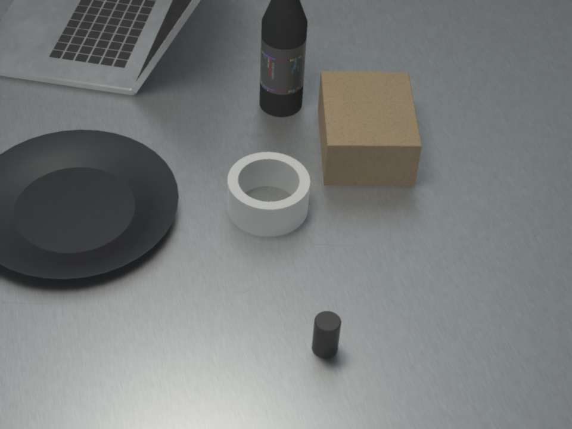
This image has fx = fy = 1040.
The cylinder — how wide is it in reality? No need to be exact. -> About 0.03 meters.
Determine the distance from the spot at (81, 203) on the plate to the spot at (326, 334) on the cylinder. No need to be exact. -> Roughly 0.38 meters in a straight line.
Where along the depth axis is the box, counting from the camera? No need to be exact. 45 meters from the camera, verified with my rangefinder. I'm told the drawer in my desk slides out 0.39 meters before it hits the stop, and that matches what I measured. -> It looks closer to 1.31 meters, so I'd double-check that 45 meters.
